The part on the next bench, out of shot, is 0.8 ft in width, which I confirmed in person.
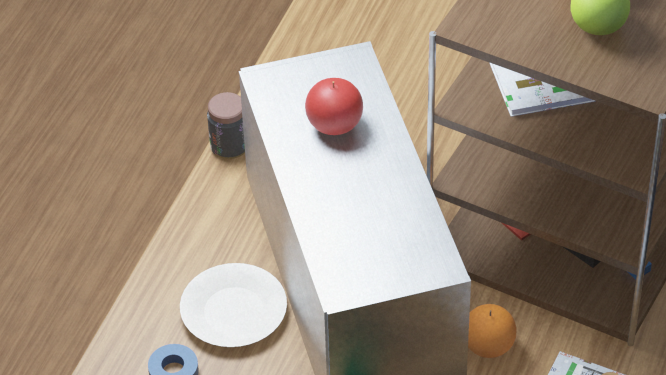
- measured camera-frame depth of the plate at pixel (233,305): 9.8 ft
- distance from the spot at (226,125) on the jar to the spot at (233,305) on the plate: 1 ft
